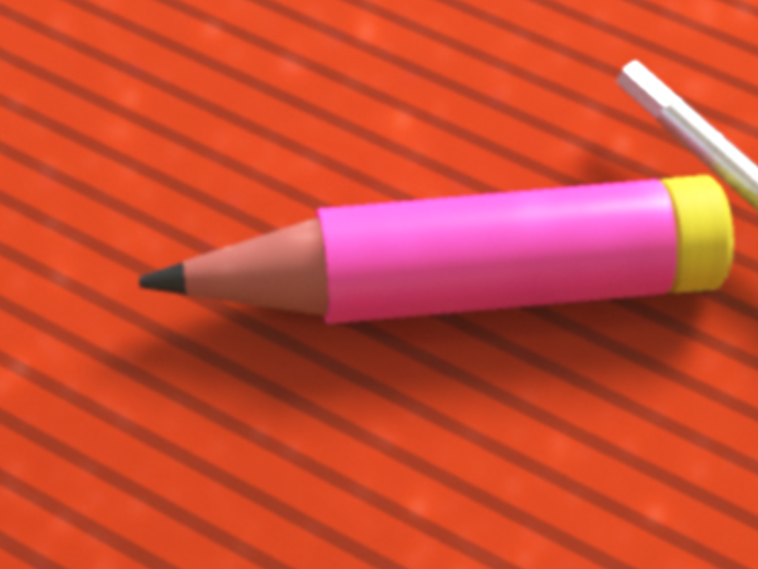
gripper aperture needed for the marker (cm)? Approx. 1.7 cm
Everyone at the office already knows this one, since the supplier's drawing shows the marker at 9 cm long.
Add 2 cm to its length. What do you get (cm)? 11 cm
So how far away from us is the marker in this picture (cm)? Approx. 25.7 cm
